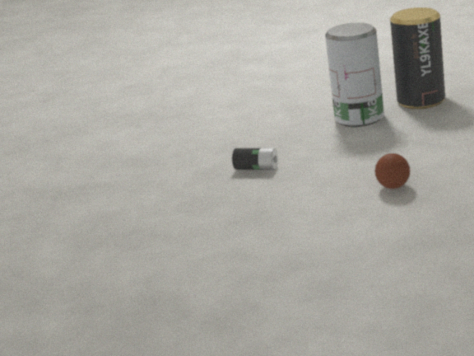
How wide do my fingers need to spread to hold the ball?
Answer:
39 millimeters
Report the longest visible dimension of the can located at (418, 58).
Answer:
132 millimeters
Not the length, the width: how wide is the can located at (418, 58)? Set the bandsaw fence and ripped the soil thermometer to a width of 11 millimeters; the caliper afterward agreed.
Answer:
64 millimeters
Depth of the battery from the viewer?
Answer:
1196 millimeters
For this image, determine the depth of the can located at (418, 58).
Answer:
1304 millimeters
